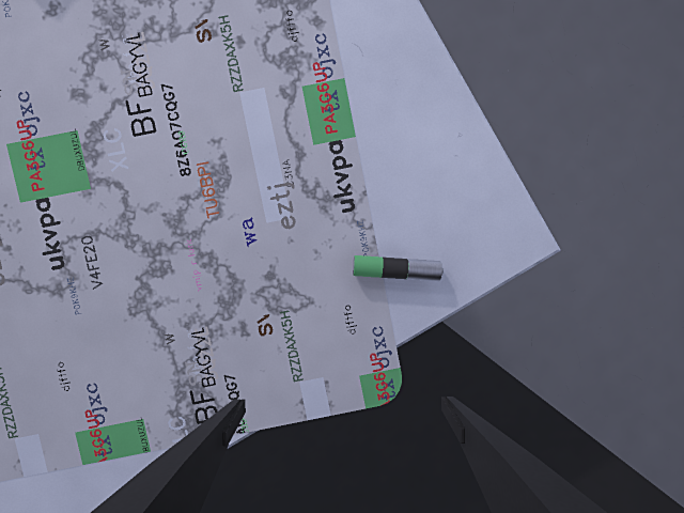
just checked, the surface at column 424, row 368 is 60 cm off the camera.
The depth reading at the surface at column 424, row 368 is 60 cm.
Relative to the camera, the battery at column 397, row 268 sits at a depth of 16.4 cm.
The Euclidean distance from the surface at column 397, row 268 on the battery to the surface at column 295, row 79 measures 10.2 cm.
